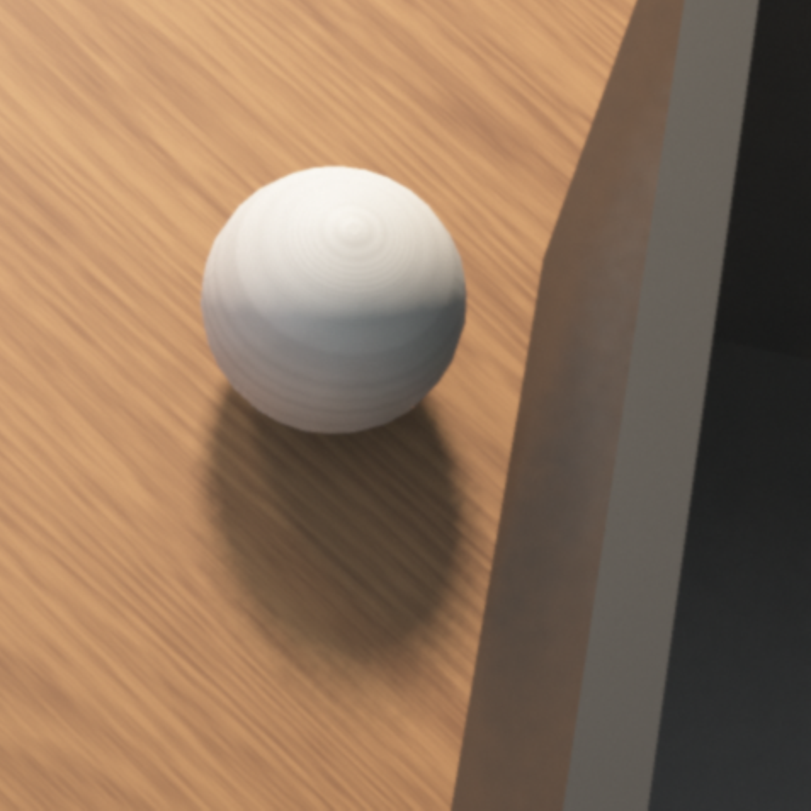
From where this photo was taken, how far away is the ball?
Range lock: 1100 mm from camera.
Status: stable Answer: 1100 mm
